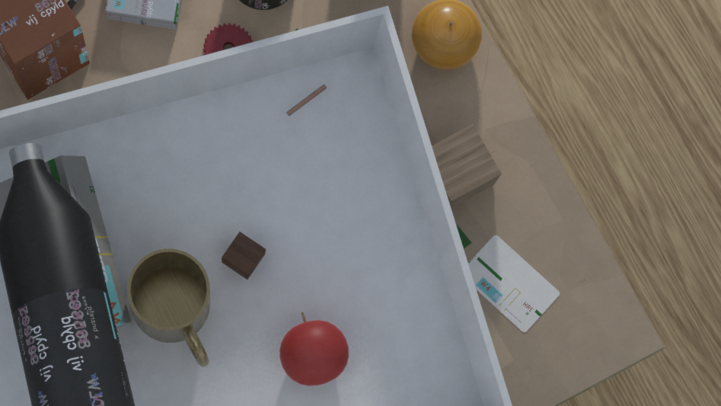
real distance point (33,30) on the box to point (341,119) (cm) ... 32
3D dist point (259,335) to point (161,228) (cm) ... 14
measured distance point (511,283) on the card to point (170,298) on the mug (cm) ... 33
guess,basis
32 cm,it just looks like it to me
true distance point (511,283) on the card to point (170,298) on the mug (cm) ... 33
